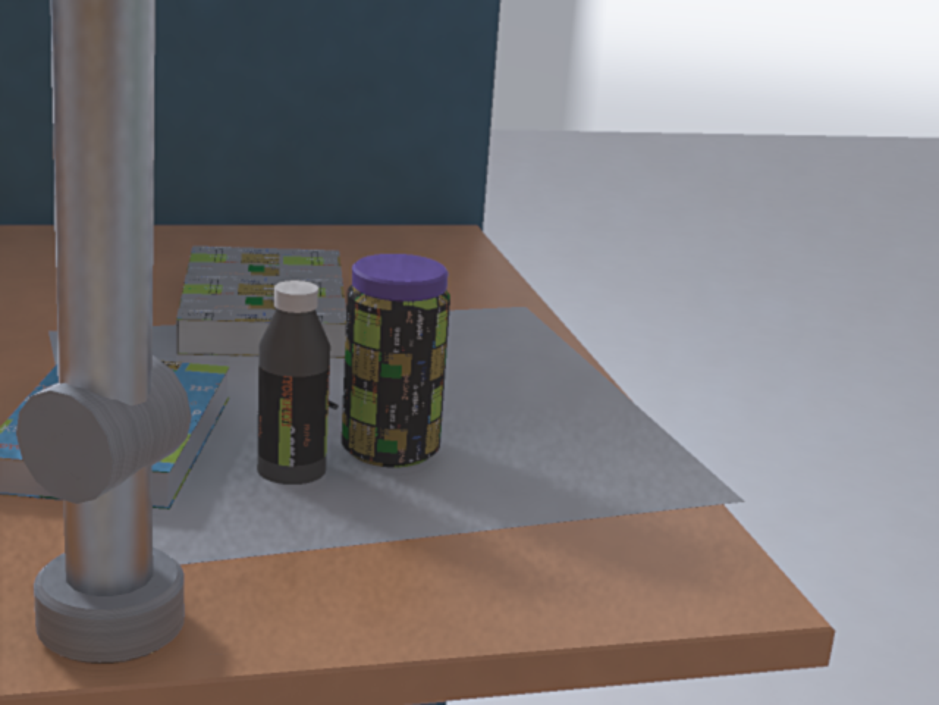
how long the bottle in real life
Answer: 14.5 centimeters.
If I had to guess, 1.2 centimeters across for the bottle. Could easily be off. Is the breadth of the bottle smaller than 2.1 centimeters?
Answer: No.
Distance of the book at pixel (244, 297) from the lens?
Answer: 124.6 centimeters.
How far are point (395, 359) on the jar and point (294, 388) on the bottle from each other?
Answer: 7.7 centimeters.
